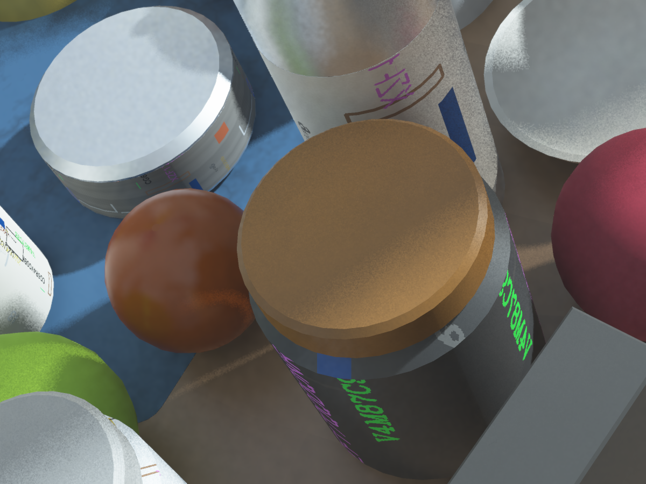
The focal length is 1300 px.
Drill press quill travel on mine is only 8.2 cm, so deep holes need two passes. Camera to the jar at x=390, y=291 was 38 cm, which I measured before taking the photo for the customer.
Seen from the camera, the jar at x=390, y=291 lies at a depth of 38 cm.
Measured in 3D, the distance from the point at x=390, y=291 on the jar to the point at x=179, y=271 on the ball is 11.8 cm.
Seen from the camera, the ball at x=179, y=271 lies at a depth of 47.4 cm.
